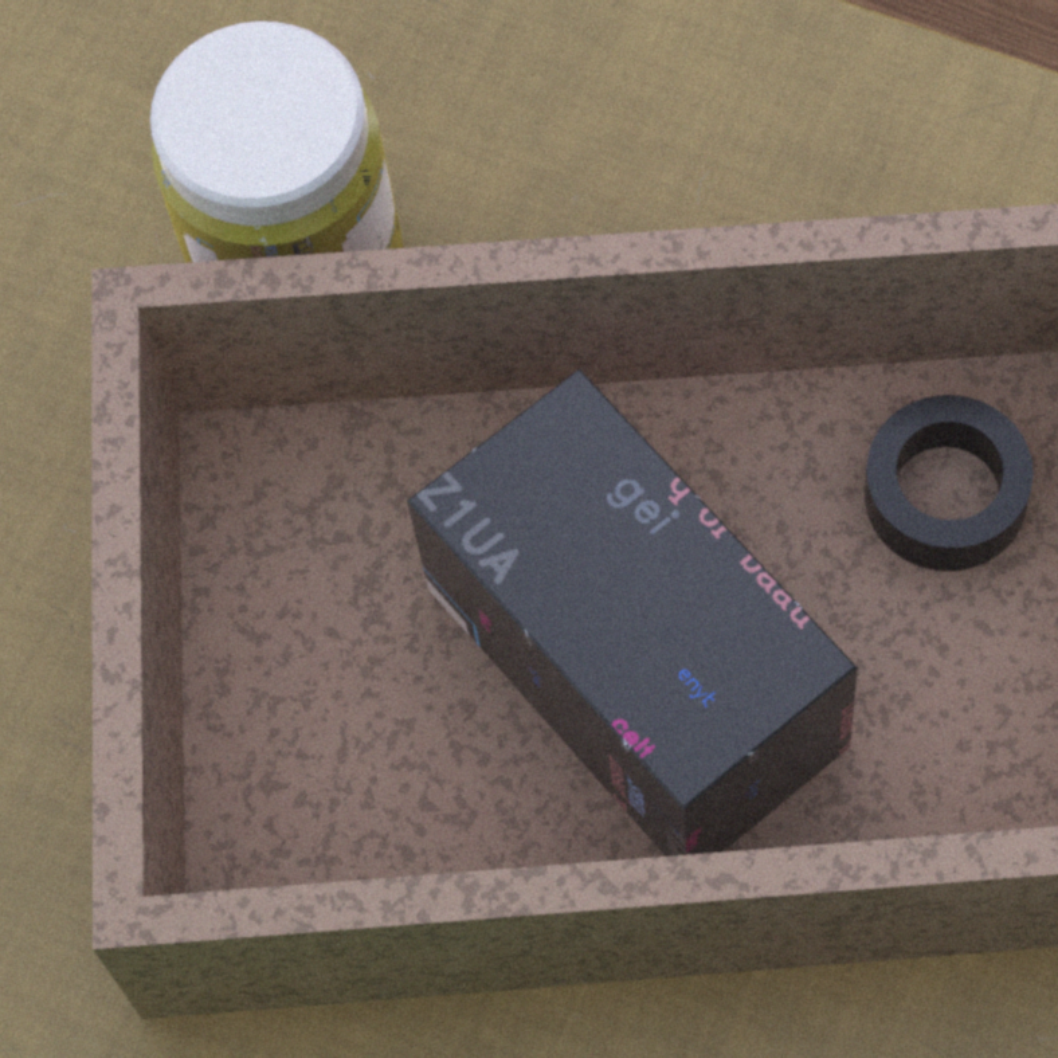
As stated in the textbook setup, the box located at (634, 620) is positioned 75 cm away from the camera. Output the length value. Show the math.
Depth ≈ 75.0 cm (as stated)
Edge pixels: (479, 444), (791, 795)
Apparent size = sqrt((791 - 479)^2 + (795 - 444)^2) = 470 px
Focal length ≈ 3250 px
Physical size = depth * apparent size / focal length = 75.0 * 470 / 3250 = 10.8 cm
